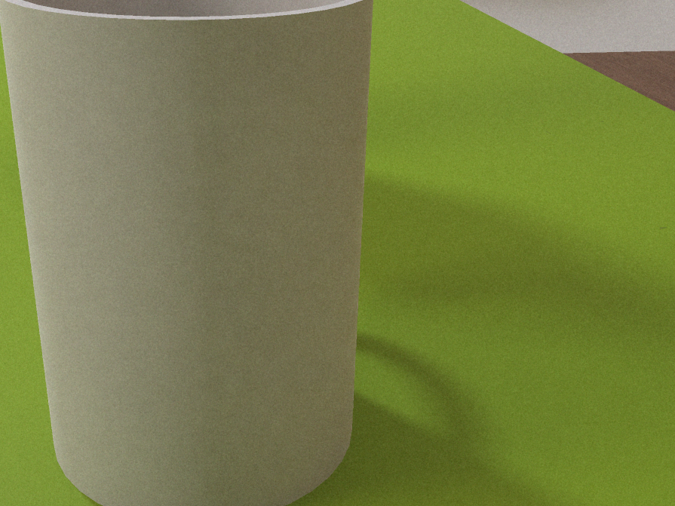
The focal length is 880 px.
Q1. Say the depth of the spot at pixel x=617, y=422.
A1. 24.3 cm.

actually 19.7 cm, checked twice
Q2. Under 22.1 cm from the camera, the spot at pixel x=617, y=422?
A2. Yes.

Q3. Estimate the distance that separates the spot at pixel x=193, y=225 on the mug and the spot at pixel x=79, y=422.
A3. 4.9 cm.

